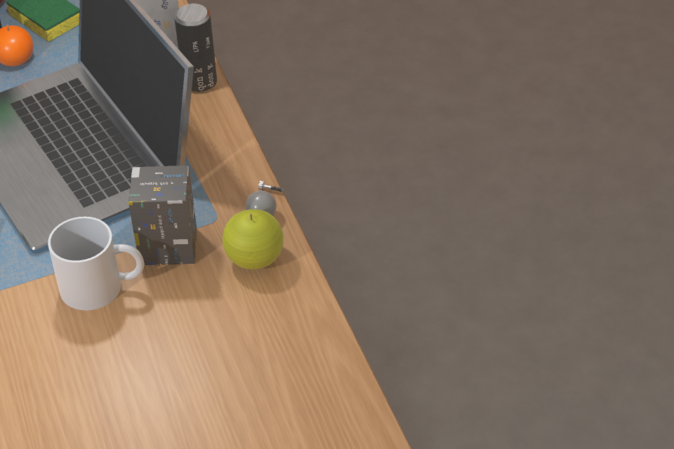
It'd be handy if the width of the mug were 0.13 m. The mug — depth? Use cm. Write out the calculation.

Physical size ≈ 11.9 cm
Opposite edges: (54, 229), (118, 293)
Size in pixels = √((118 - 54)² + (293 - 229)²) = 91 px
Focal length ≈ 1390 px
Distance = focal length · physical size / size in pixels = 1390 · 11.9 / 91 = 181.8 cm
